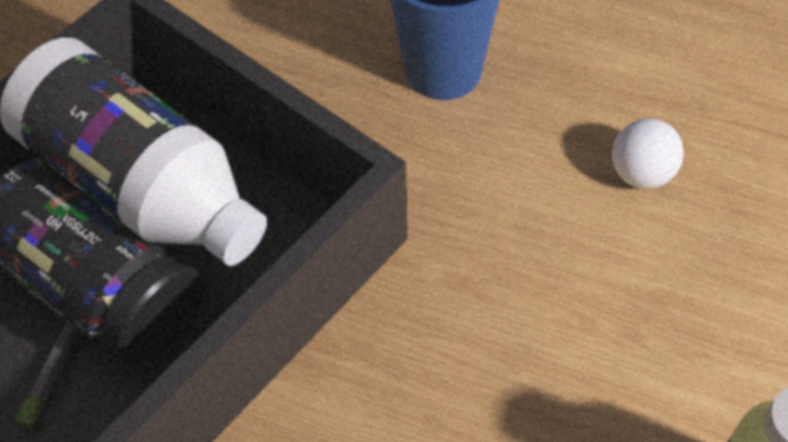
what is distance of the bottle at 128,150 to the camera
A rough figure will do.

0.56 m

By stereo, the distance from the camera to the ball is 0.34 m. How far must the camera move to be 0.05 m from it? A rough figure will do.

0.29 m

